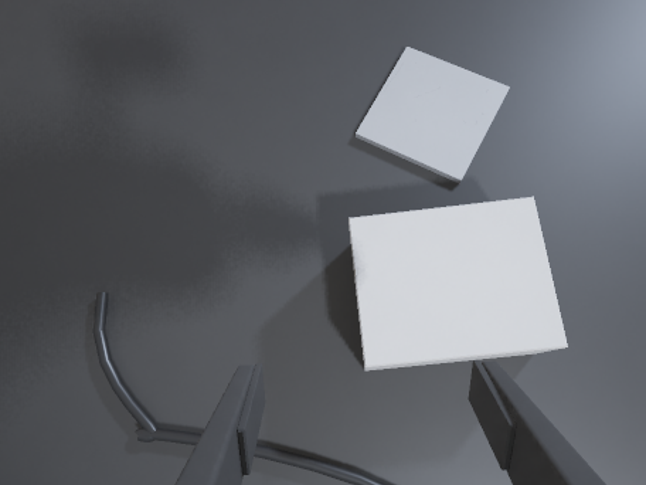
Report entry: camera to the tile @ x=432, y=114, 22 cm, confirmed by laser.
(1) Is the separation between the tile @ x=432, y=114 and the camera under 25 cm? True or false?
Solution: true
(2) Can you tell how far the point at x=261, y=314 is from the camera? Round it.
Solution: 20 cm
